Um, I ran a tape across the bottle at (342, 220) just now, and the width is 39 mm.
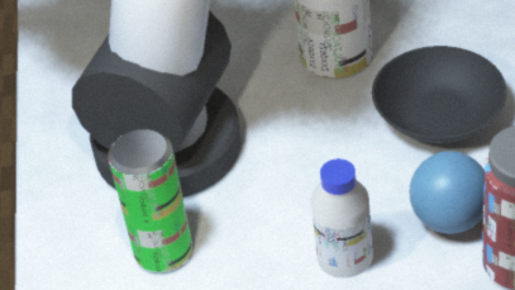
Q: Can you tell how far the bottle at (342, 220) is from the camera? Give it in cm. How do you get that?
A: Actual span = 3.9 cm (from the question)
Endpoints: (312, 220), (370, 215)
Apparent span = √((370 − 312)² + (220 − 215)²) = 58 px
Focal length ≈ 1370 px
Depth = focal length × actual span / apparent span = 1370 × 3.9 / 58 = 92.1 cm
